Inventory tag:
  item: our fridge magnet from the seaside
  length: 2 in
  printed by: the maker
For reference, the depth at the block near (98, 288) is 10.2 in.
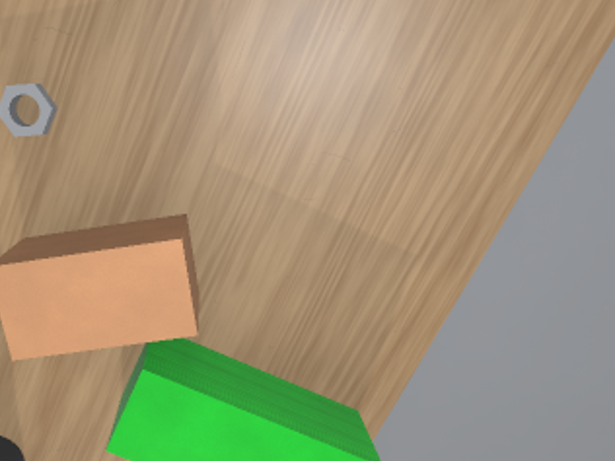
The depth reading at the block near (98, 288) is 10.2 in.
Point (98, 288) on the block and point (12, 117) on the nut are 3.6 in apart.
